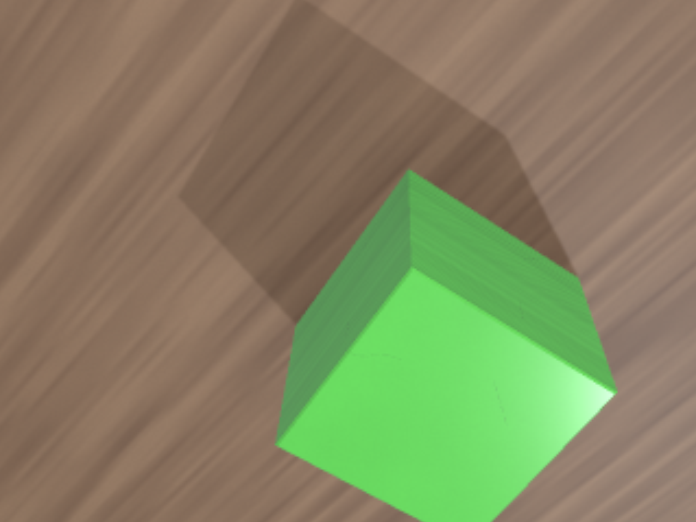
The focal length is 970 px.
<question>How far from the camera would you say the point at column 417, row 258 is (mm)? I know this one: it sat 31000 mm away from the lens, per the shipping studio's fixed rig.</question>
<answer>That 31000 mm doesn't fit this picture. I'd estimate 202 mm.</answer>
